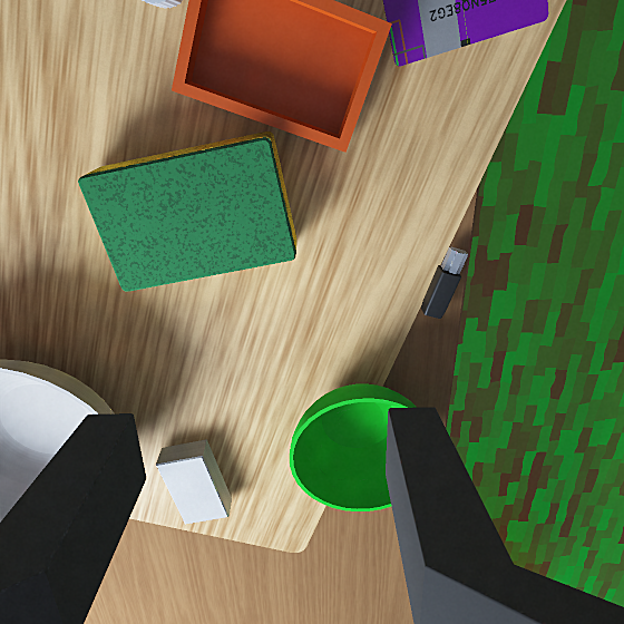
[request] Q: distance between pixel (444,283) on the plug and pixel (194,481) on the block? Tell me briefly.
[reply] Between pixel (444,283) on the plug and pixel (194,481) on the block, the distance is 25.1 centimeters.
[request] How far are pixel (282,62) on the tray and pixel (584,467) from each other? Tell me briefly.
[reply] Taking depth into account, pixel (282,62) on the tray and pixel (584,467) are 147.7 centimeters apart.
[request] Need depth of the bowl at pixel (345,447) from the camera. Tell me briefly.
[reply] The camera is separated from the bowl at pixel (345,447) by 40.7 centimeters.
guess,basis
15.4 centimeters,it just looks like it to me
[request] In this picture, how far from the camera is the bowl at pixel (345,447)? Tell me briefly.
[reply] The distance between the lens and the bowl at pixel (345,447) is 40.7 centimeters.
